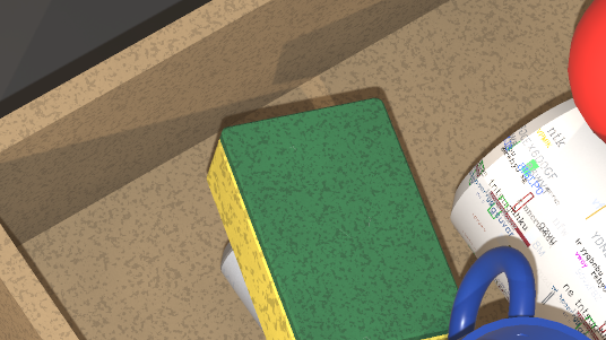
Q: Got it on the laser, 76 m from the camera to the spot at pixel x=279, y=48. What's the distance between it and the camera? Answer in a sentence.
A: About 1.73 m, going by the photo. Is 76 m a typo?
